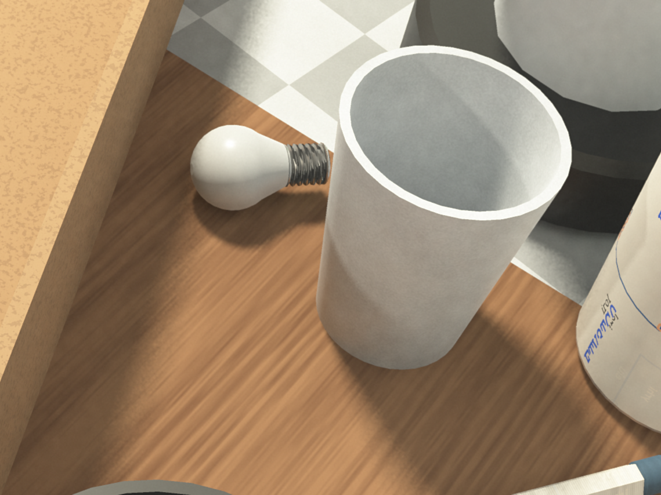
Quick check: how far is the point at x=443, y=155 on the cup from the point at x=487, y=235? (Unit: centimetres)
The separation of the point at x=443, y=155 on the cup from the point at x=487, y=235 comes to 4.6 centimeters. 4.6
